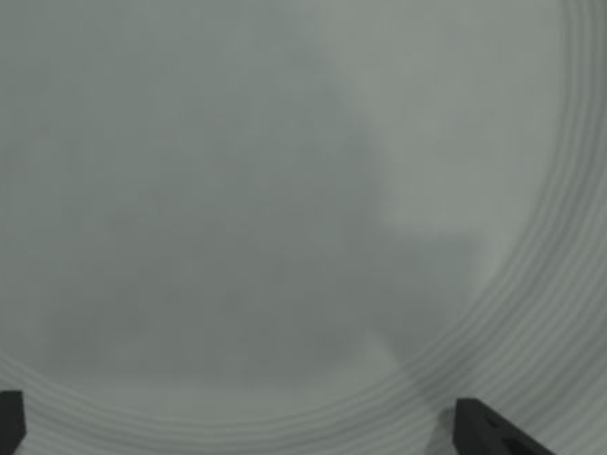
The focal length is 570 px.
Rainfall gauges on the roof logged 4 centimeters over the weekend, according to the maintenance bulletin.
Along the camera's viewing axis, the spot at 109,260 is 11.5 centimeters out.
